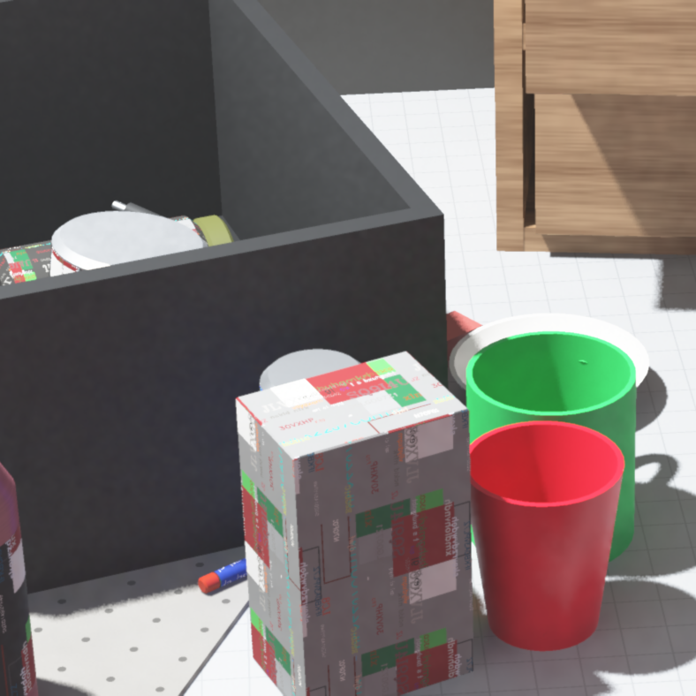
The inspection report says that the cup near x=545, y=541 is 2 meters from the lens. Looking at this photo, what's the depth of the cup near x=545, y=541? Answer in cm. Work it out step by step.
Distance from the camera: about 200.0 cm (from the question)
So the depth is 200.0 cm.
